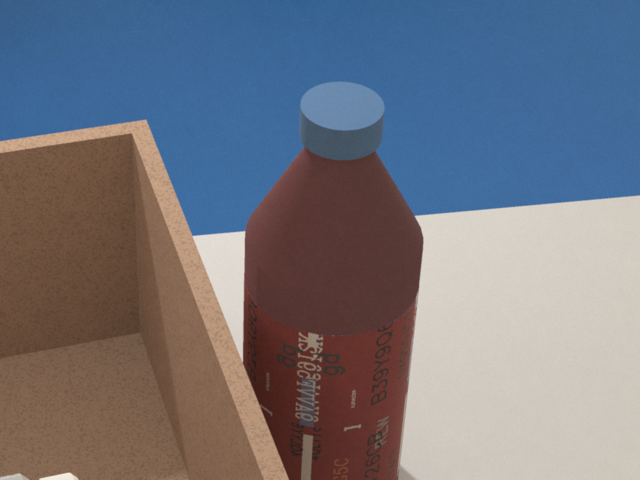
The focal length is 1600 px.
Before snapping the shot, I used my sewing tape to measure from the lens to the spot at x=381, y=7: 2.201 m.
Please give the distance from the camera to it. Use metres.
2.201 m
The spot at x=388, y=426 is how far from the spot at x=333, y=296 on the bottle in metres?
0.084 m
